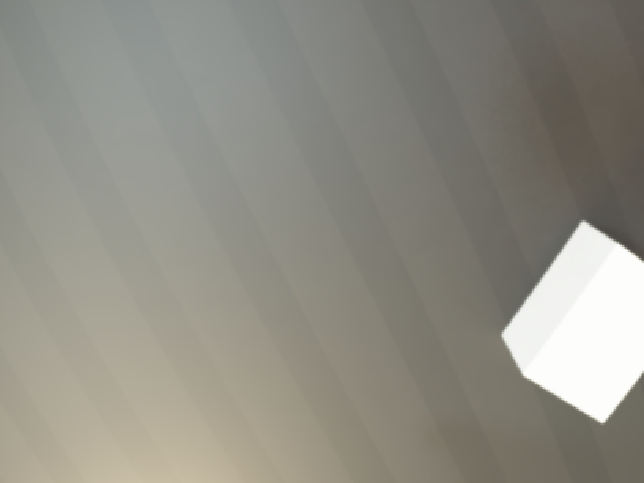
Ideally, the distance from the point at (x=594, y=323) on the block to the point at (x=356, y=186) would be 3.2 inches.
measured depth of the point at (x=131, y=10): 7.6 inches.
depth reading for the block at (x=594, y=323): 6.9 inches.
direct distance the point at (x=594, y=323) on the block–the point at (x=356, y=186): 3.1 inches.
